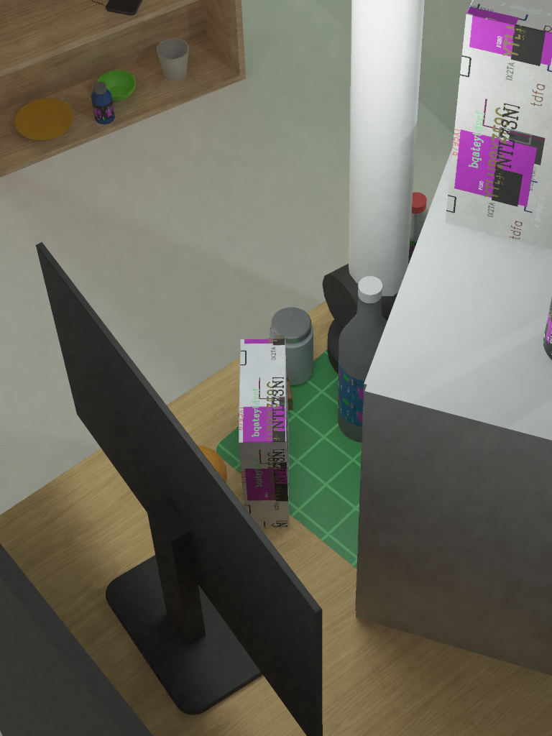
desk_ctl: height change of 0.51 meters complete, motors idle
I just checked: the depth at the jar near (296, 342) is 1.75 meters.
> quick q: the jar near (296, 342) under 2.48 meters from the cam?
Yep.
